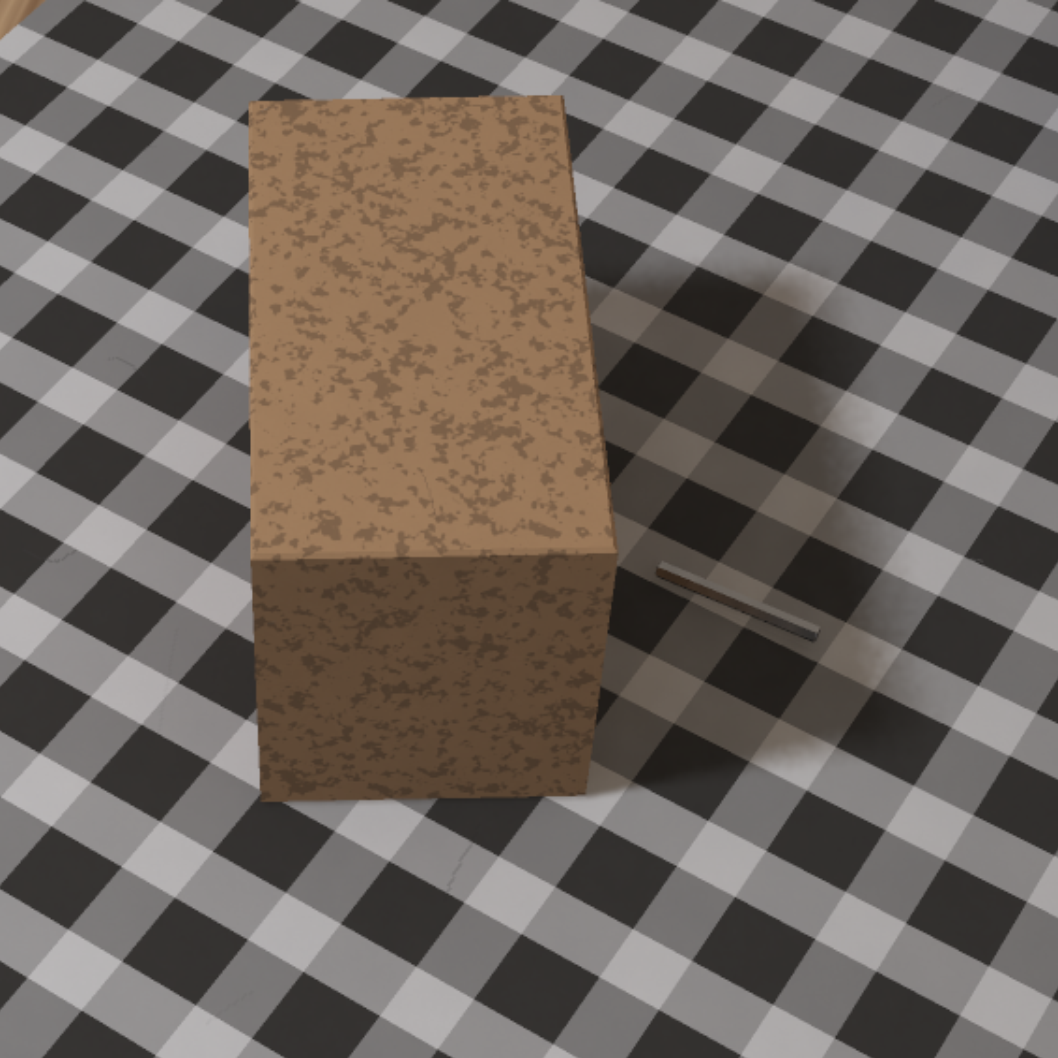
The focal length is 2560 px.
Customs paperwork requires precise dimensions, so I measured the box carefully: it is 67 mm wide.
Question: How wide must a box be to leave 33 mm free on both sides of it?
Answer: 133 mm

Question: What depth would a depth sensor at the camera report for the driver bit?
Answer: 559 mm

